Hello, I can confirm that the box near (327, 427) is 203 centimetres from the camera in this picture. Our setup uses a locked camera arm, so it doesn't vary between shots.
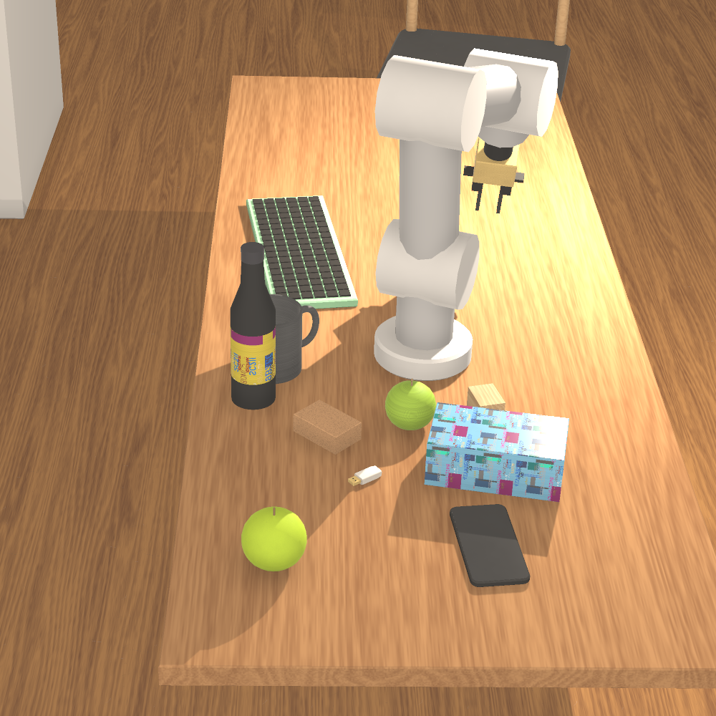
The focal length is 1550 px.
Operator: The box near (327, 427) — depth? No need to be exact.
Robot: Measured from the camera, the box near (327, 427) is 203 centimetres away.
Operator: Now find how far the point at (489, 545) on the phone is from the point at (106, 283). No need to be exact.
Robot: The distance from the point at (489, 545) on the phone to the point at (106, 283) is 210 centimetres.
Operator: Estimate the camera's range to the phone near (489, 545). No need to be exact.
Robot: The depth of the phone near (489, 545) is 186 centimetres.
